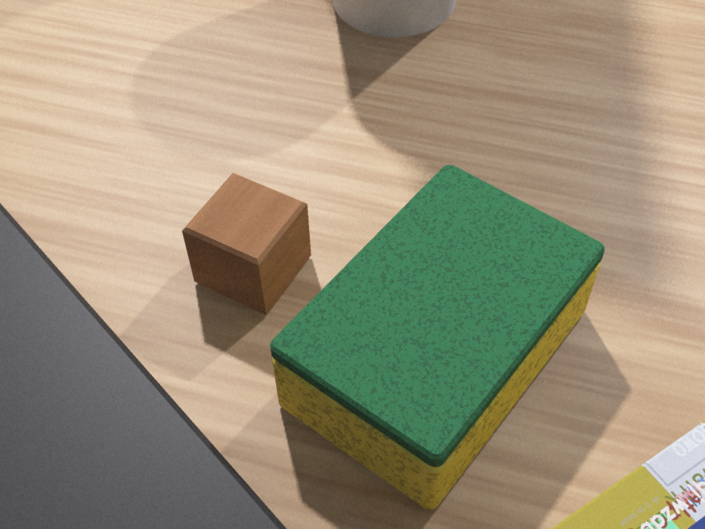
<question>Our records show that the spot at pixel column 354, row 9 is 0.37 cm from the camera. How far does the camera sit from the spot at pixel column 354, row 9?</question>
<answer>I think there's been a mix-up: it looks like 0.37 metres, not 0.37 cm.</answer>
